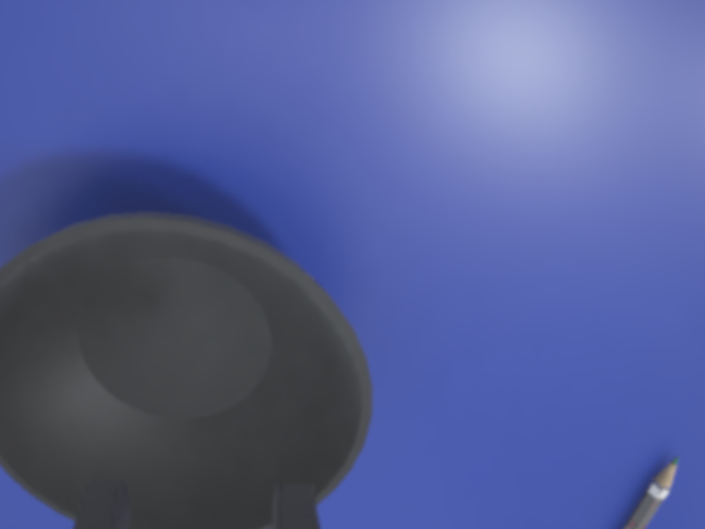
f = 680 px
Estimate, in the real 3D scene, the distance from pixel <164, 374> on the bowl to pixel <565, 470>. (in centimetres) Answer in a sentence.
I'd say 16.4 cm.

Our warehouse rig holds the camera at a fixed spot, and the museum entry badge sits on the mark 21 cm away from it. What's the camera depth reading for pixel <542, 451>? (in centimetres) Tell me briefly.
About 25.3 cm from the camera.

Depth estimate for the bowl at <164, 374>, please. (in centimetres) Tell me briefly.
About 21.2 cm from the camera.

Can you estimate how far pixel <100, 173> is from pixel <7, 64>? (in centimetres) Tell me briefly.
Roughly 4.1 cm.

